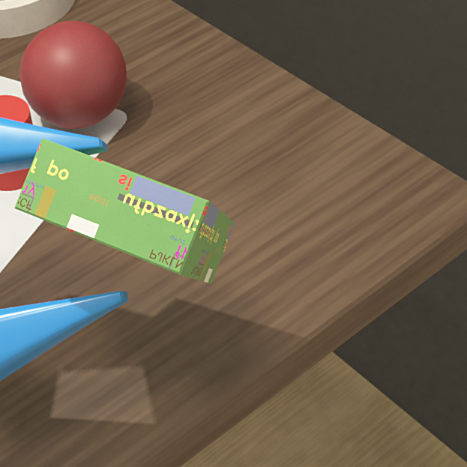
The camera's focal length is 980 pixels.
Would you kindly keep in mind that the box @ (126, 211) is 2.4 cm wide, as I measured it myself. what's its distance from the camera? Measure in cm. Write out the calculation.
Real size = 2.4 cm (your figure)
Opposite edges: (112, 246), (140, 175)
Size in pixels = √((140 - 112)² + (246 - 175)²) = 76 px
Distance from the camera = focal length · real size / size in pixels = 980 · 2.4 / 76 = 30.9 cm
